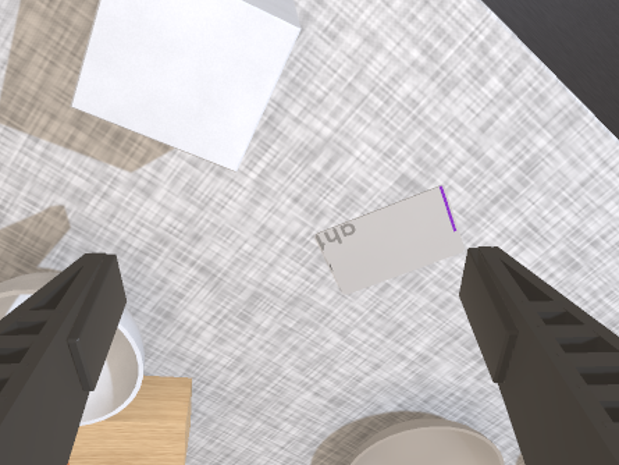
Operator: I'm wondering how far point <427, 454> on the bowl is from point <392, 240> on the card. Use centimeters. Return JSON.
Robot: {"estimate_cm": 22}
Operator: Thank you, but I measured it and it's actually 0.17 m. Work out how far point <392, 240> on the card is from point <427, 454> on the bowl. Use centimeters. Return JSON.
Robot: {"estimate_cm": 17}
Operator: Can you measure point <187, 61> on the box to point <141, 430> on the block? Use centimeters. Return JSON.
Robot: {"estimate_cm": 20.7}
